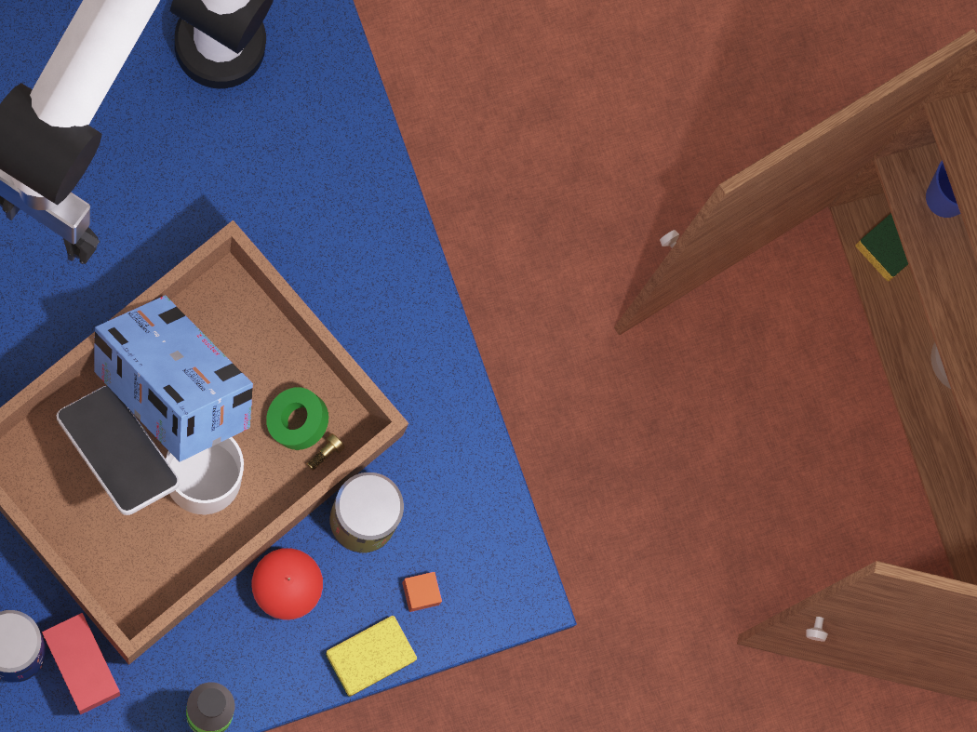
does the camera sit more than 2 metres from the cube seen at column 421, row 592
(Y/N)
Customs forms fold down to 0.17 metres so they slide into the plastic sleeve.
Y.

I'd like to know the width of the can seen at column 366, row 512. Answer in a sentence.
It measures about 0.07 metres.

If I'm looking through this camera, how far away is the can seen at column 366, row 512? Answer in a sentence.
I'd estimate 2.96 metres.

